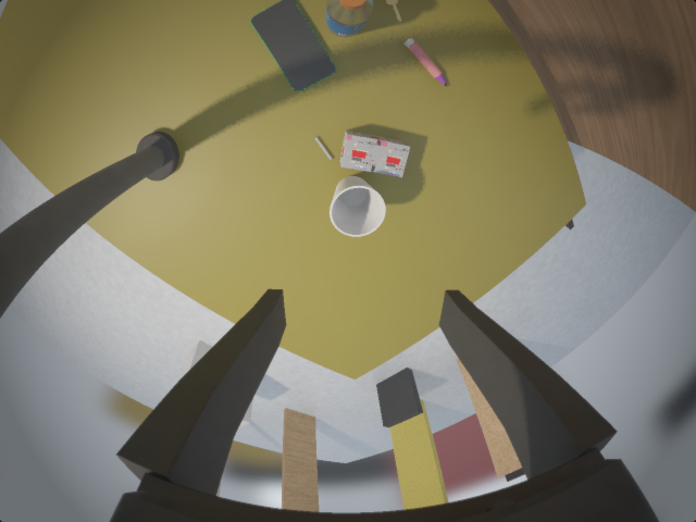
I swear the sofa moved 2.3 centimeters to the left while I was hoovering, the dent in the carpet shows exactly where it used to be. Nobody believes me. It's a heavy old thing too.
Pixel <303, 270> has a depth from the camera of 55.4 centimeters.
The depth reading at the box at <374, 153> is 38.5 centimeters.
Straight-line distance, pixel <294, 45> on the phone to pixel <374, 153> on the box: 21.3 centimeters.
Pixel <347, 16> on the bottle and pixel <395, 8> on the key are 13.6 centimeters apart.
